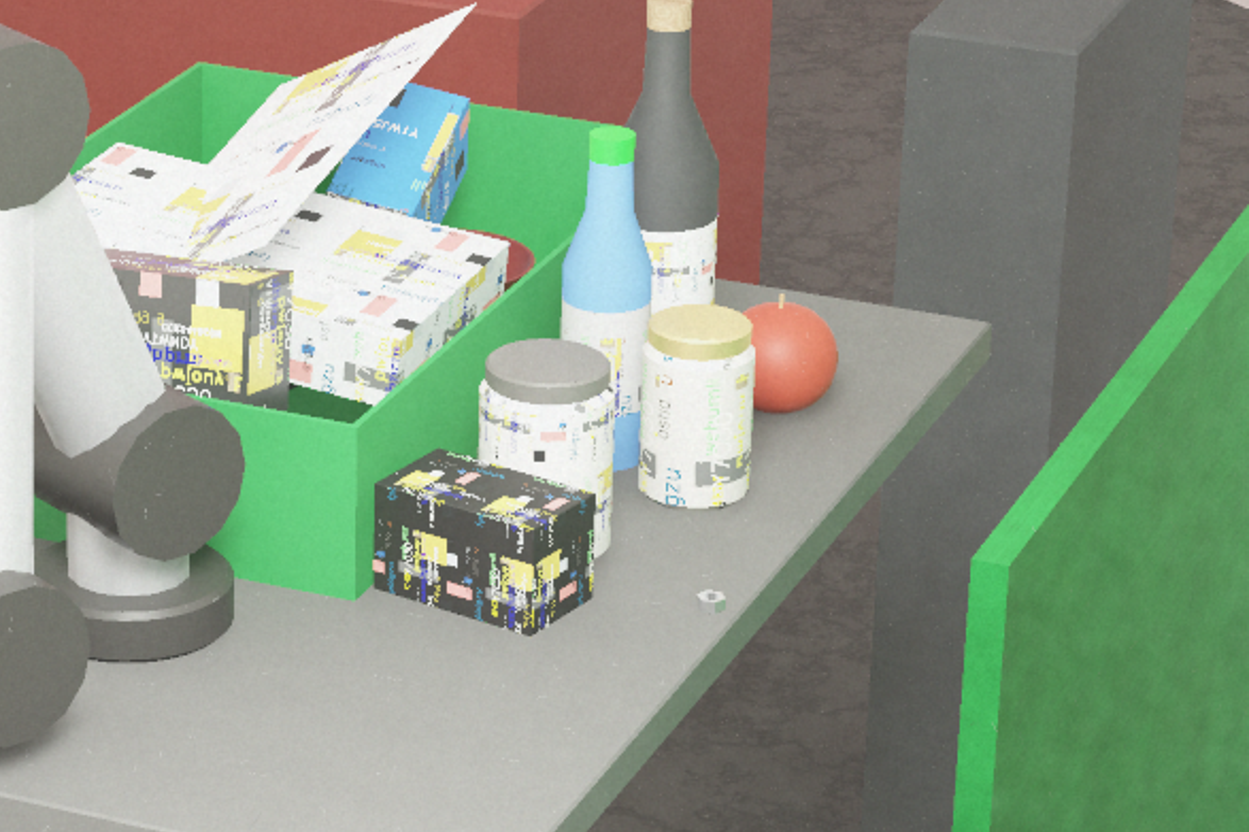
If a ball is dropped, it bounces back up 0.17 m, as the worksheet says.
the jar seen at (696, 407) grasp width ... 0.07 m.
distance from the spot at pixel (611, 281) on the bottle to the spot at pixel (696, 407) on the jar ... 0.11 m.
